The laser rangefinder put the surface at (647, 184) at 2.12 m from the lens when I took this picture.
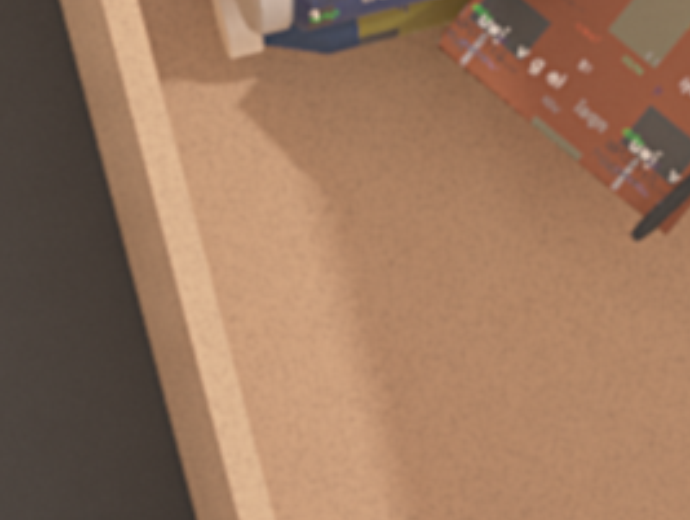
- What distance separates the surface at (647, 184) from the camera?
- The depth is 2.12 m.
